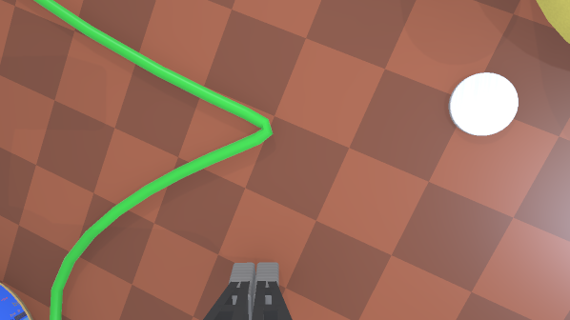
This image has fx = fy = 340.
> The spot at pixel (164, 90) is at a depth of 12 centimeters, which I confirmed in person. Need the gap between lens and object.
12 centimeters.
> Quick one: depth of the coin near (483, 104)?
About 10.2 centimeters.
